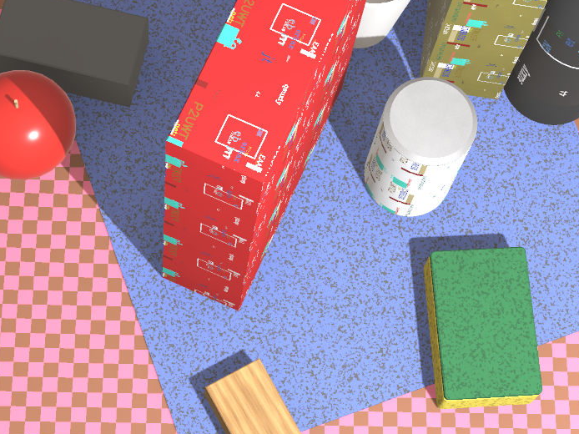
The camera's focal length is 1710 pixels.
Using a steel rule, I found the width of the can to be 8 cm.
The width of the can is 8 cm.
